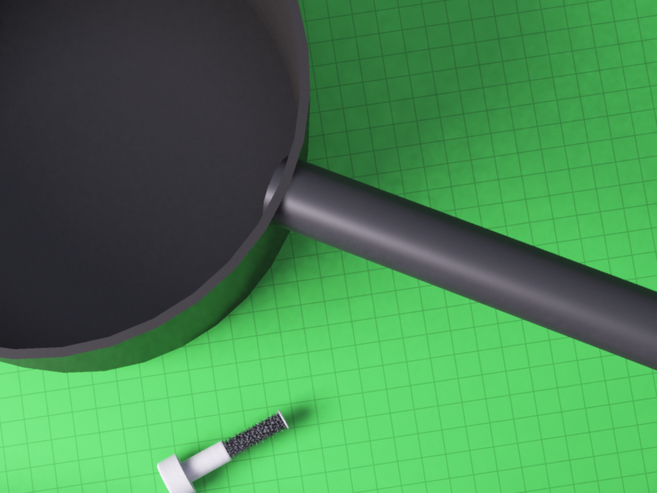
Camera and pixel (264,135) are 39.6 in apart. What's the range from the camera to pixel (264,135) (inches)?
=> 39.6 in from the camera.
